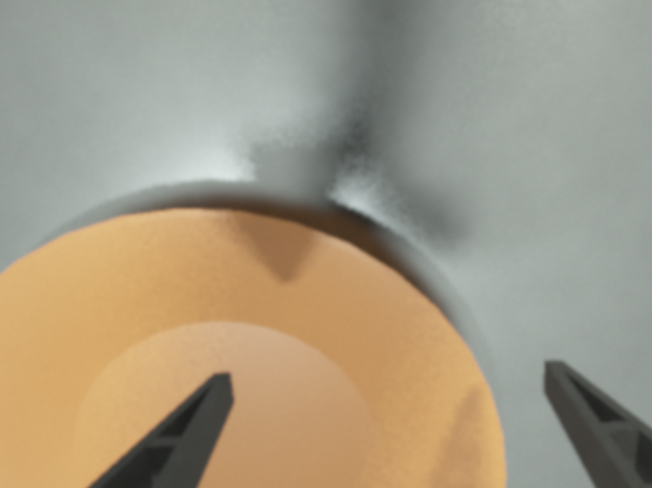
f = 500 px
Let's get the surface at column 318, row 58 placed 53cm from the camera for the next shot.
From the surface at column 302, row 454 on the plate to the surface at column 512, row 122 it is 15cm.
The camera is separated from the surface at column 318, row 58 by 17cm.
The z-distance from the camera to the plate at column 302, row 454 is 20.2cm.
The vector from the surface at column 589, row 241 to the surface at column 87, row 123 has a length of 18.3cm.
